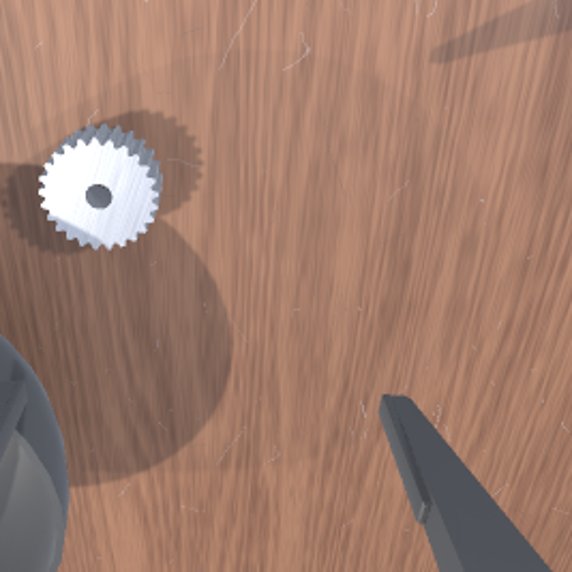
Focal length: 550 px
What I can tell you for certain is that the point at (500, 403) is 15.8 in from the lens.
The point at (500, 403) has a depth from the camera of 15.8 in.
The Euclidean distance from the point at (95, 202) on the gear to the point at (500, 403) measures 11.6 in.
